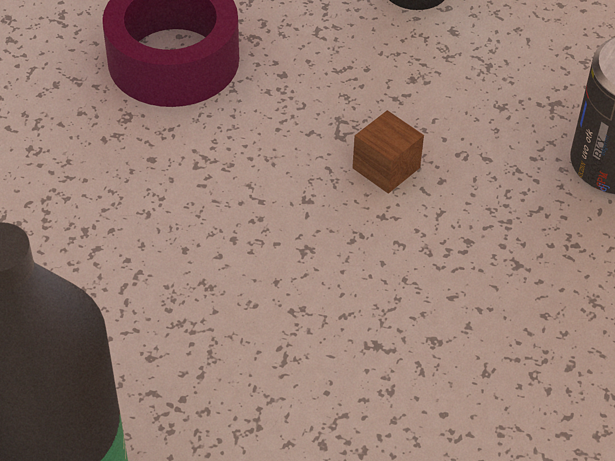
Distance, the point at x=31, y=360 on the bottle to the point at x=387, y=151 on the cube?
I'd say 45.2 centimetres.
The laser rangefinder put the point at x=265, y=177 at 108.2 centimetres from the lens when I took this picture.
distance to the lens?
Based on your figure, 108.2 centimetres.
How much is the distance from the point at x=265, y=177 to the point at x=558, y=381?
It comes to 27.6 centimetres.
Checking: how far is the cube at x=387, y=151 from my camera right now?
105.1 centimetres from the camera.
